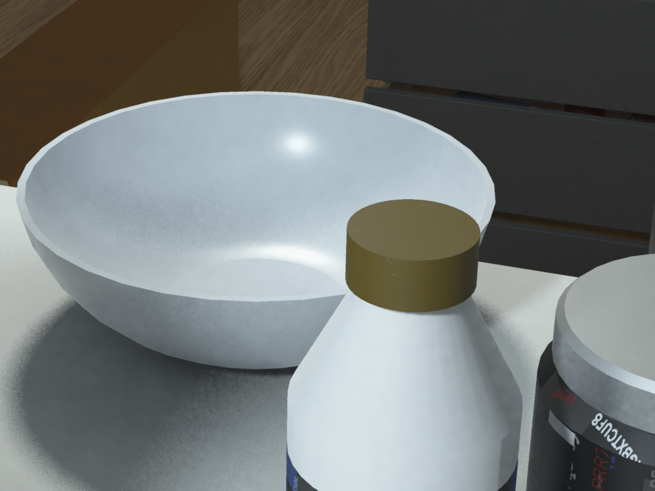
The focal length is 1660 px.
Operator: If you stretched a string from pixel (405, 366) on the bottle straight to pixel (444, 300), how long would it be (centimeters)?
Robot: Estimated: 1.7 cm.
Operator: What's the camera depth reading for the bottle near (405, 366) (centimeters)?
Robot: I'd estimate 36.9 cm.
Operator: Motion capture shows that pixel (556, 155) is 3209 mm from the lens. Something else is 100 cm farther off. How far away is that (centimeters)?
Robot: That comes to 420.9 cm.
